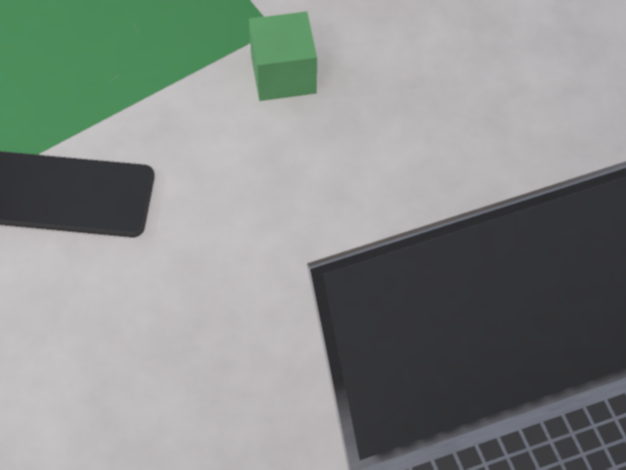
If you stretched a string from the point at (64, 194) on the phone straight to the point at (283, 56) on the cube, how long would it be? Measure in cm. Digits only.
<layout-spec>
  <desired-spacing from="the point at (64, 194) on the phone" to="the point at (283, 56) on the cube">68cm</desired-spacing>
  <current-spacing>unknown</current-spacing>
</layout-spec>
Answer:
23.1
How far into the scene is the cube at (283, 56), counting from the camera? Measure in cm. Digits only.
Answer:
132.5
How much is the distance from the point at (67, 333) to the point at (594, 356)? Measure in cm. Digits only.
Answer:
43.6
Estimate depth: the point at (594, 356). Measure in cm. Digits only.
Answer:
118.6
